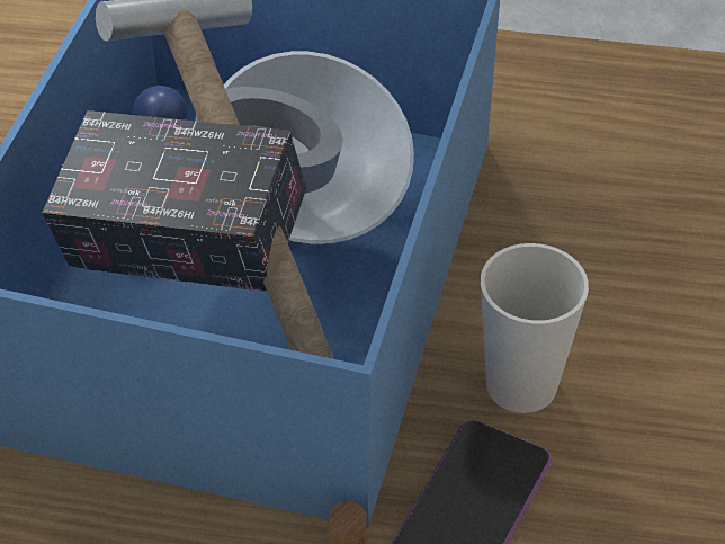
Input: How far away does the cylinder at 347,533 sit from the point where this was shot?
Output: approximately 43.4 inches
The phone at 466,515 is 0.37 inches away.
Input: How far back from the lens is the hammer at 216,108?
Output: approximately 44.9 inches
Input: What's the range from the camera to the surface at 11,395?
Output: approximately 45.2 inches
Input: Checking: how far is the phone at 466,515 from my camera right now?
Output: That 0.37 inches doesn't fit this picture. I'd estimate 45.3 inches.
